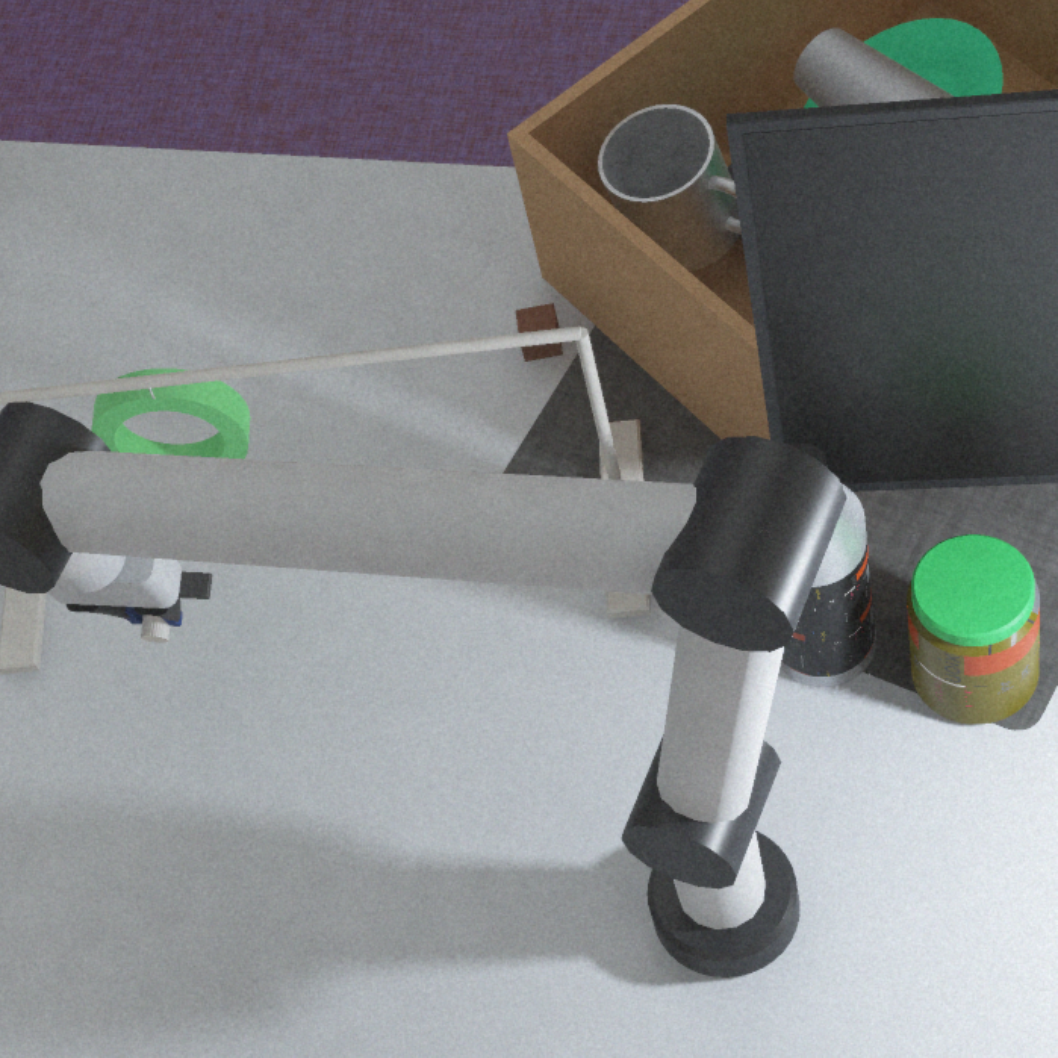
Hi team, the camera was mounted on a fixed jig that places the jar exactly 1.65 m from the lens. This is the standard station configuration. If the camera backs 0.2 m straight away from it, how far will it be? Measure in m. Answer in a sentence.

Going by the figure you gave, it's 1.85 m.

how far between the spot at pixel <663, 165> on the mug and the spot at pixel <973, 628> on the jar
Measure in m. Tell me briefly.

Straight line: 0.47 m.

